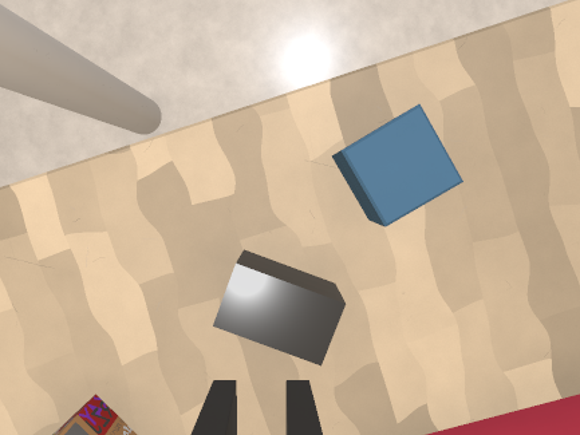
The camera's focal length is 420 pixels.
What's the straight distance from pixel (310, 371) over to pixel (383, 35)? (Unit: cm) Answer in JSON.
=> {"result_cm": 95}
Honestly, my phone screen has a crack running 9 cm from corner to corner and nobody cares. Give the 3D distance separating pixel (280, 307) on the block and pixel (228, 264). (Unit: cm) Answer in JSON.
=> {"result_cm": 6}
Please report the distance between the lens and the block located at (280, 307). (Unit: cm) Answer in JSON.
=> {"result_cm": 21}
